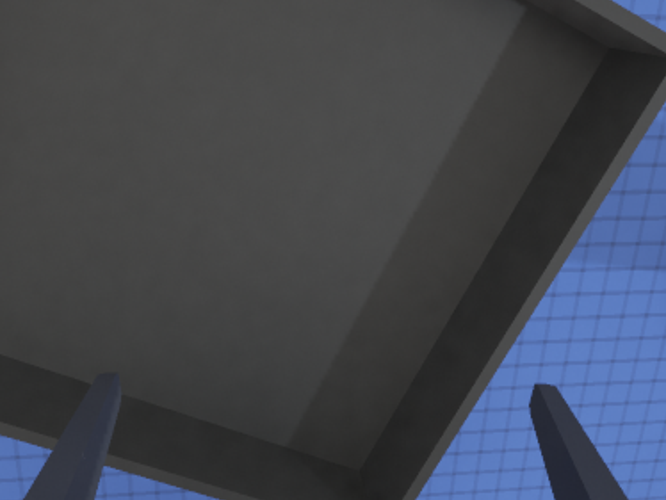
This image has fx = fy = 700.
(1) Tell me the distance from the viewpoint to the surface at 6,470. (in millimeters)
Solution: Close to 364 mm.
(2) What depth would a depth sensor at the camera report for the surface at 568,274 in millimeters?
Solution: 380 mm.
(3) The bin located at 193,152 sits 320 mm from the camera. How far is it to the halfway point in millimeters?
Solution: That would be 160 mm.
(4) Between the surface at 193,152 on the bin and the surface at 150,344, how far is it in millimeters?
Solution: I get 102 mm.
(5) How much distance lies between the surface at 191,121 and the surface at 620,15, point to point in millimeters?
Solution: Straight line: 183 mm.
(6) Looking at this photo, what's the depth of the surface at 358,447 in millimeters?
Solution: Depth: 396 mm.
